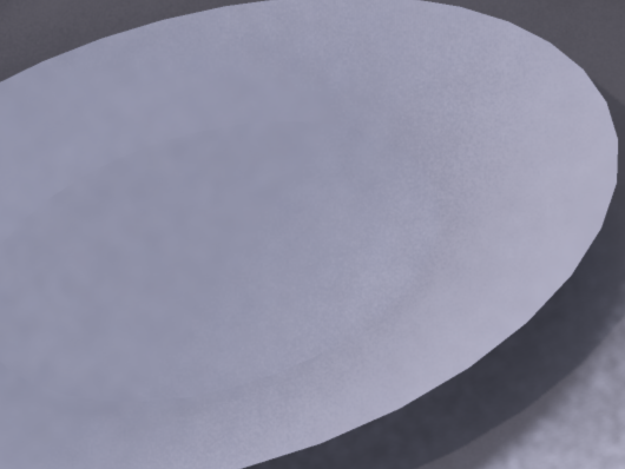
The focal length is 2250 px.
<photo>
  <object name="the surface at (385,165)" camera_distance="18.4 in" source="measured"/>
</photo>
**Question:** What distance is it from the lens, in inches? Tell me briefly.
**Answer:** Based on your figure, 18.4 in.

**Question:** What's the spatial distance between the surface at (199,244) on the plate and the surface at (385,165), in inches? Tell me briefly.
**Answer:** 1.7 in

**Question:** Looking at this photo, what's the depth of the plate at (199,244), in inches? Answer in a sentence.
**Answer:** The camera is 18 in from the plate at (199,244).

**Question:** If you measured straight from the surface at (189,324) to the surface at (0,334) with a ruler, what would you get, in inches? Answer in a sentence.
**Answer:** I get 1.6 in.

